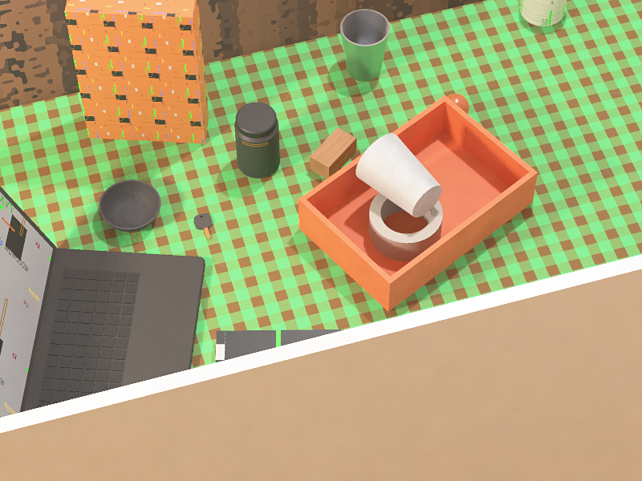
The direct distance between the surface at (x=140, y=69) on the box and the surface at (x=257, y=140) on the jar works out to 0.2 metres.
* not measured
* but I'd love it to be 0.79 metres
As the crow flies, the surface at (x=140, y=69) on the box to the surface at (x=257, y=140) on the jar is 0.2 metres.
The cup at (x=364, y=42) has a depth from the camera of 2.74 metres.
